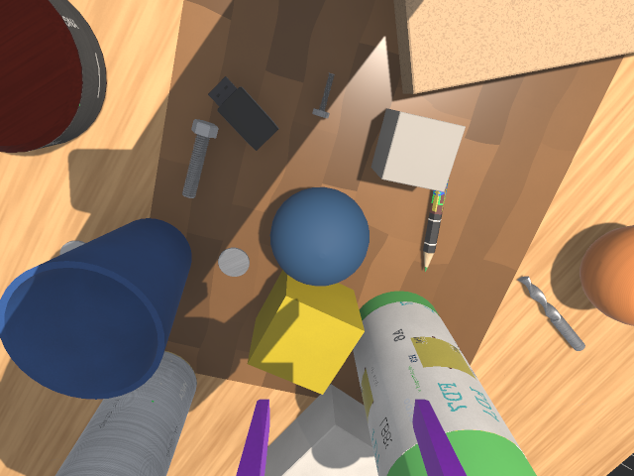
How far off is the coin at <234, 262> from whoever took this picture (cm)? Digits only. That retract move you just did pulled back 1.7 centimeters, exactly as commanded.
26.4
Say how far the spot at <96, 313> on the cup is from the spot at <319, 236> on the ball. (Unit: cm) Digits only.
13.5
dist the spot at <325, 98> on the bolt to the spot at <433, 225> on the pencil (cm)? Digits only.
10.2
